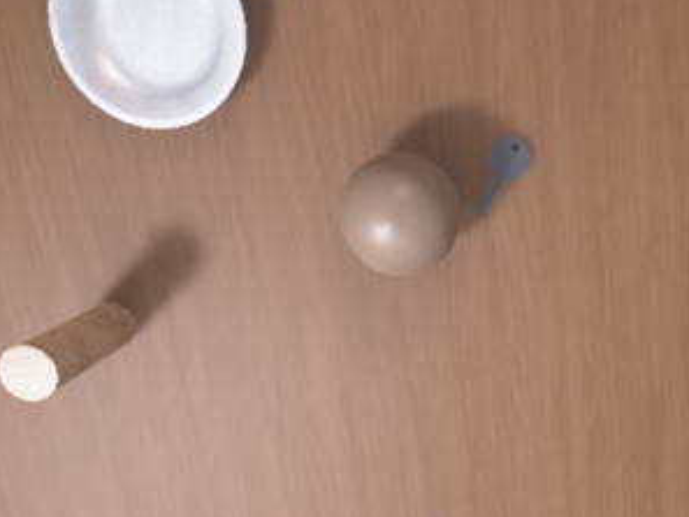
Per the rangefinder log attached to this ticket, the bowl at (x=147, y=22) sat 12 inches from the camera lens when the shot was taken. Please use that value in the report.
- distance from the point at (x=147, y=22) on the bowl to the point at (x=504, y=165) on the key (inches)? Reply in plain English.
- I get 5.1 inches.
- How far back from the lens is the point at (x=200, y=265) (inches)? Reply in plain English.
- It's 12.6 inches away.
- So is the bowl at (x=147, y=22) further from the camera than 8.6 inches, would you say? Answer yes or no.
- yes
